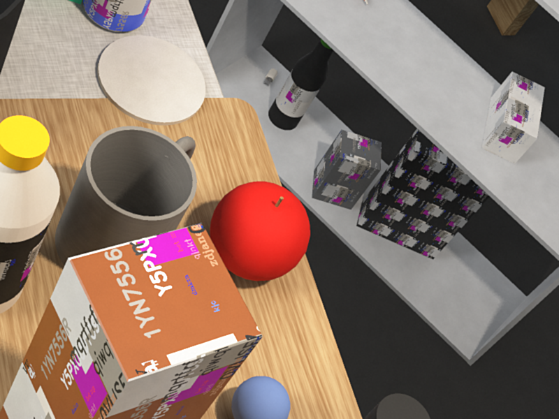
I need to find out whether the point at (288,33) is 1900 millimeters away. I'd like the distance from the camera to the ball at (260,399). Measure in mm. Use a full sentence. Seen from the camera, the ball at (260,399) lies at a depth of 783 millimeters.
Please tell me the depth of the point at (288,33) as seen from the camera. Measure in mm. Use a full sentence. The distance between the lens and the point at (288,33) is 2343 millimeters.
